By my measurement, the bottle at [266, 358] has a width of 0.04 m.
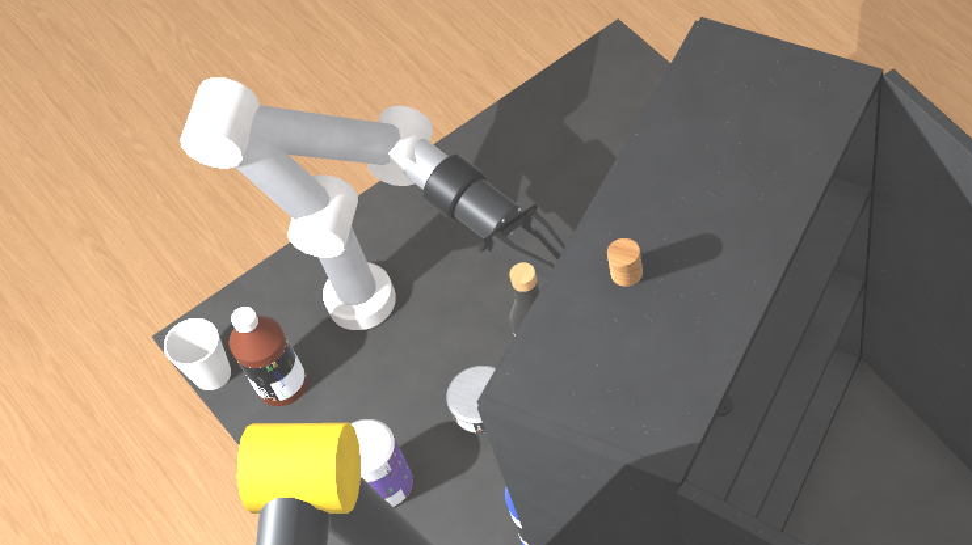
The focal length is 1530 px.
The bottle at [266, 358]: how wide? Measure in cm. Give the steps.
Actual size ≈ 4.0 cm (from the question)
No estimate is needed, so the answer is 4.0 cm.
